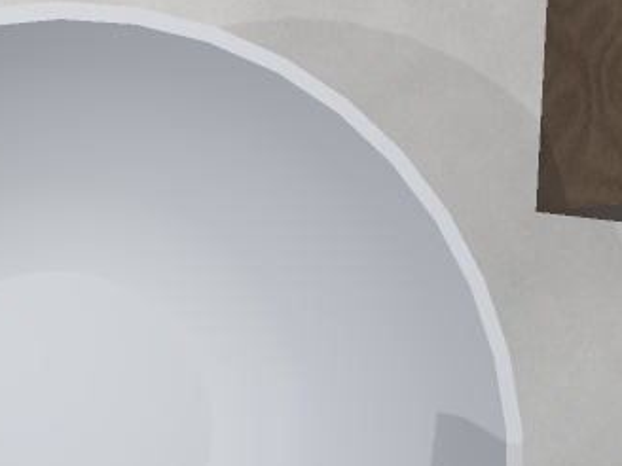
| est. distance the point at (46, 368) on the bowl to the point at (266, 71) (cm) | 7.6 |
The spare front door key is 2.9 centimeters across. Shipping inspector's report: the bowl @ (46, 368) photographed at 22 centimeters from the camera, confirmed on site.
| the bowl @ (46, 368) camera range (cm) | 22 |
